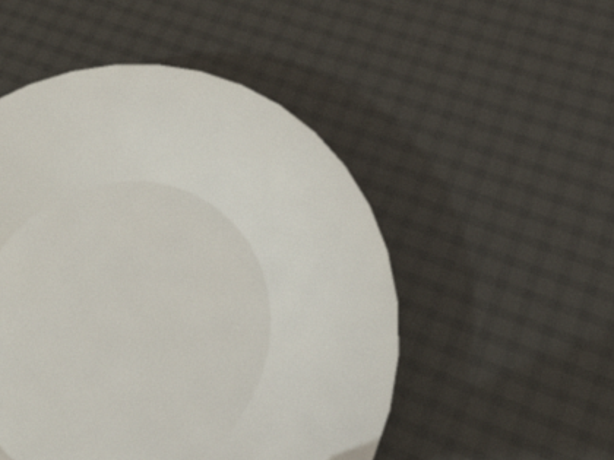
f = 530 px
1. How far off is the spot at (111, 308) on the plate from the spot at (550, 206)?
6.5 in
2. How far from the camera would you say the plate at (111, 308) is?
7.3 in
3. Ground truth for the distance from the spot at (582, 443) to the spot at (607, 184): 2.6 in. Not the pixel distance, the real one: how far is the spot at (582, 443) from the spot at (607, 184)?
2.6 in
